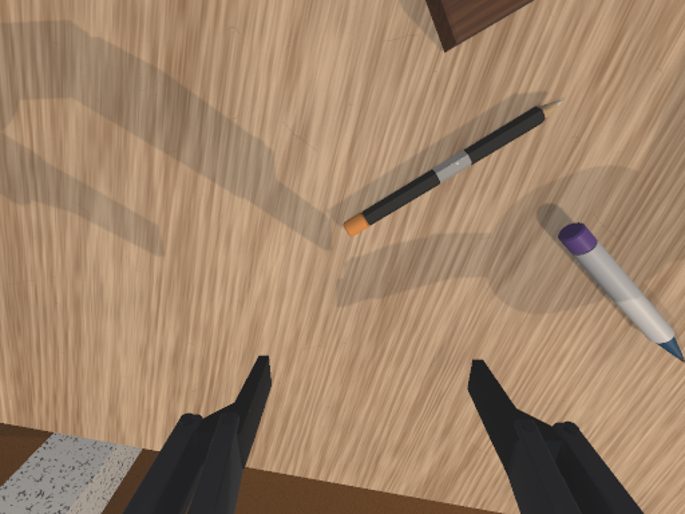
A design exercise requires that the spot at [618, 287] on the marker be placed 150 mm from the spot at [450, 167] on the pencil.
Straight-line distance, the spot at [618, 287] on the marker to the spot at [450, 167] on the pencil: 126 mm.
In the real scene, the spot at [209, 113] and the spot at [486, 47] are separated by 144 mm, point to point.
